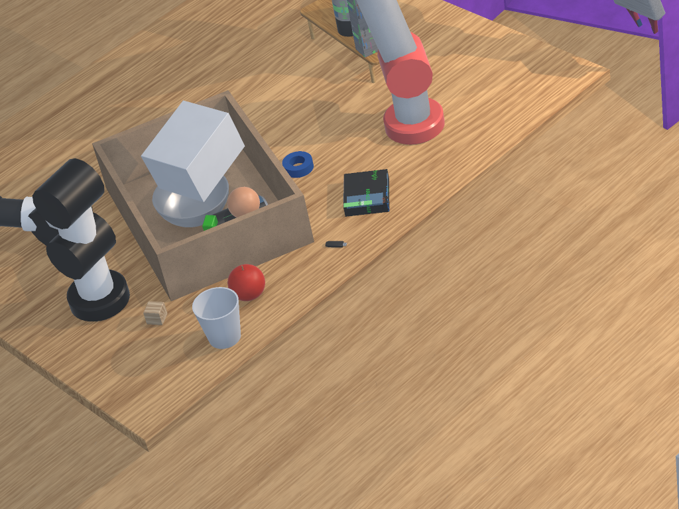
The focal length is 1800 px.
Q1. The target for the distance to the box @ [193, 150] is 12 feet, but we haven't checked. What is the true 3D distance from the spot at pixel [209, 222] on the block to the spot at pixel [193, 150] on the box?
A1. 0.5 feet

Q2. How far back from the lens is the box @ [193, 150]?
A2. 11.3 feet

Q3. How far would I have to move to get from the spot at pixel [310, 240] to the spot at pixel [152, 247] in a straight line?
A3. 1 foot

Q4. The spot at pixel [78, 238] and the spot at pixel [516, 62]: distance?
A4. 3.5 feet

